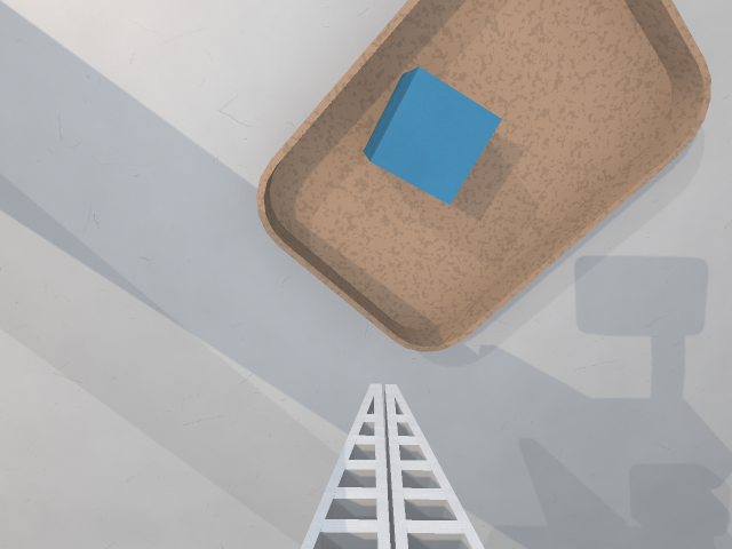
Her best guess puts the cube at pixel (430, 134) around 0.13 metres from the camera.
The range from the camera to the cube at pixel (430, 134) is 0.153 metres.
